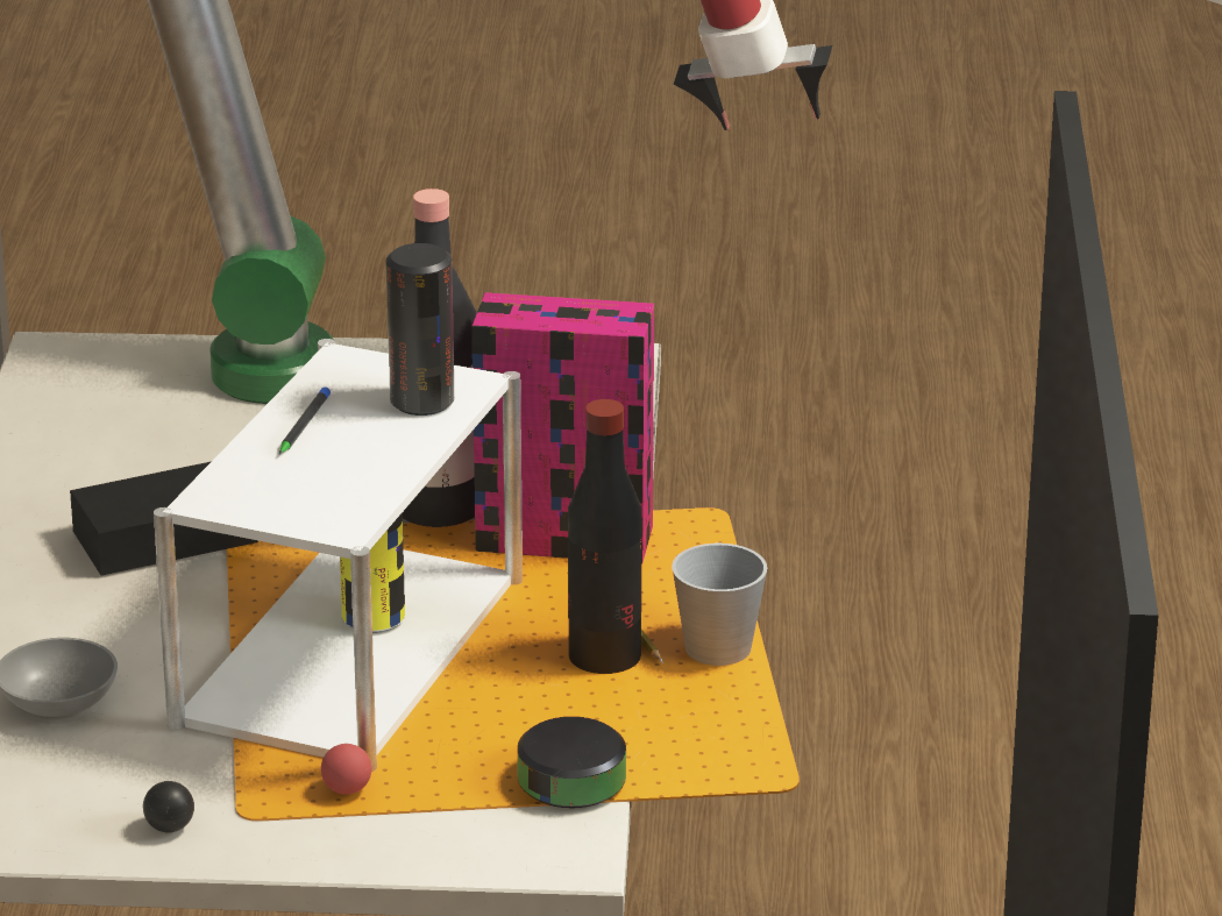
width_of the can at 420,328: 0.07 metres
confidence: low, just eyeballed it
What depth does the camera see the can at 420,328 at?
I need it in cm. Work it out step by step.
Actual span ≈ 5.2 cm
Edge pixels: (387, 330), (452, 328)
Span in pixels = √((452 - 387)² + (330 - 328)²) = 65 px
Focal length ≈ 3860 px
Depth = focal length × actual span / span in pixels = 3860 × 5.2 / 65 = 308.8 cm
